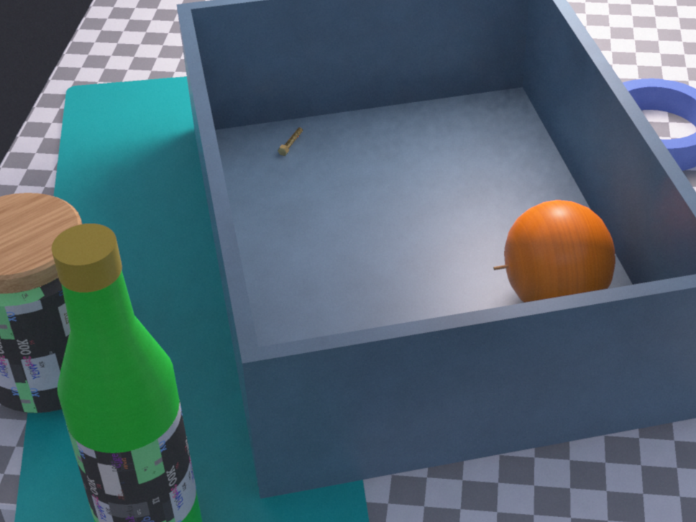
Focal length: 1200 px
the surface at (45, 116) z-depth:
105.6 centimeters
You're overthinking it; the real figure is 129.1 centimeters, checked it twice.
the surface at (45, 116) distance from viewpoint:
129.1 centimeters
